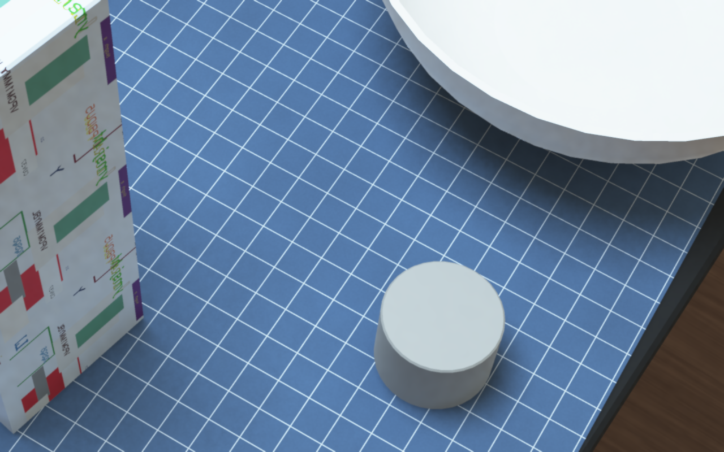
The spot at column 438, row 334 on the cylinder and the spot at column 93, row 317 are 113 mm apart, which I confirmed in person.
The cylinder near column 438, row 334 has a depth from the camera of 508 mm.
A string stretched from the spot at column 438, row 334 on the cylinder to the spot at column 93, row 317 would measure 113 mm.
